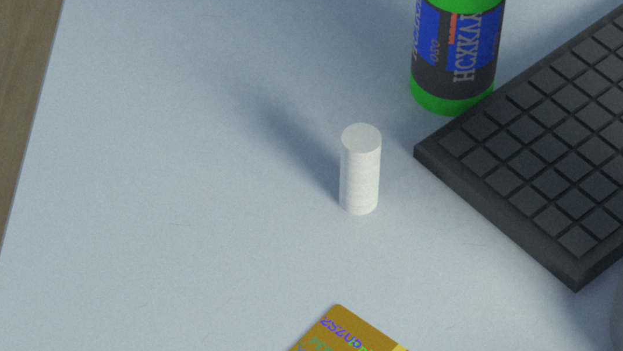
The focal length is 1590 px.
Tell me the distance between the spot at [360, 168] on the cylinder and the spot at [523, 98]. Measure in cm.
12.7 centimeters.
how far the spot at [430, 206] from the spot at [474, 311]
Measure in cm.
7.6 centimeters.
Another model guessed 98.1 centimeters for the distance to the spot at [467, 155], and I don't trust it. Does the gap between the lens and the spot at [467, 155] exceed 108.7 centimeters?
No.
